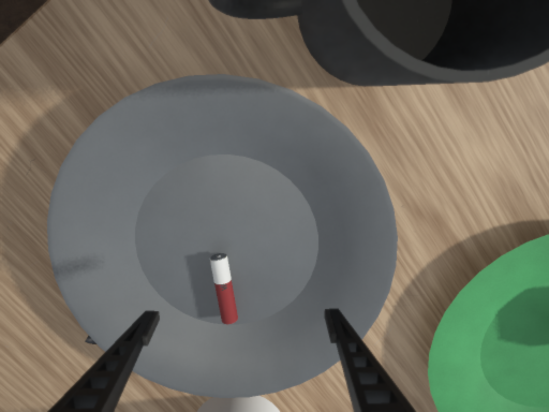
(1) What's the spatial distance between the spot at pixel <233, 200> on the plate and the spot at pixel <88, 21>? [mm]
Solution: 120
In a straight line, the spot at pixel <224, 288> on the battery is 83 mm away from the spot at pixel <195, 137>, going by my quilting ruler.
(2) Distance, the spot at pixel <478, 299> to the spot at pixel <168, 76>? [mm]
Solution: 207
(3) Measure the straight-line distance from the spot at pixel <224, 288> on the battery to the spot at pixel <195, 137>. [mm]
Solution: 83
